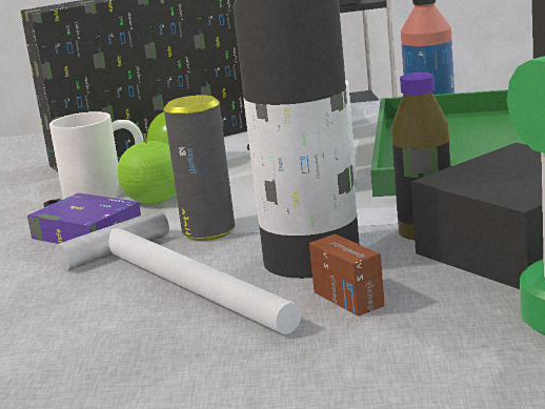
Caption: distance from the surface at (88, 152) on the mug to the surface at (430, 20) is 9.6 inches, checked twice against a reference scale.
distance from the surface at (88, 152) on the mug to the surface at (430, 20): 9.6 inches
